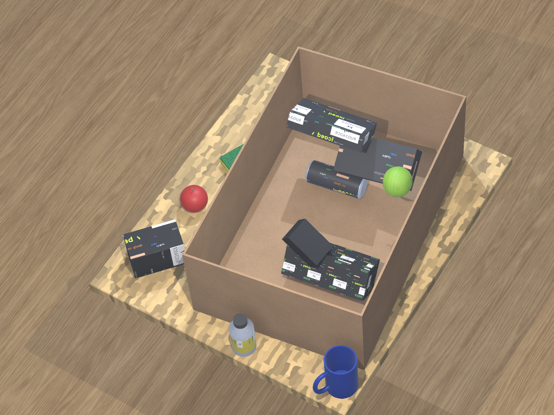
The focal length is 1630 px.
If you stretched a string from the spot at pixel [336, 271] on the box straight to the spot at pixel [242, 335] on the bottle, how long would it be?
0.8 feet
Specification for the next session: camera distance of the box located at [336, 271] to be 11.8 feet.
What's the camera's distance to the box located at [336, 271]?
11.4 feet
